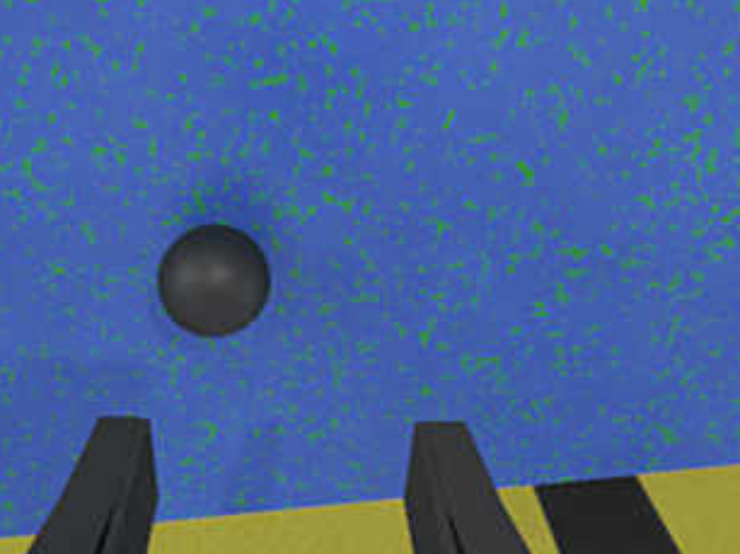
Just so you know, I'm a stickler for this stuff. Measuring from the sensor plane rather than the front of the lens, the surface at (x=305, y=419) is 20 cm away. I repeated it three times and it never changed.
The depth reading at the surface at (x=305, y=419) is 20 cm.
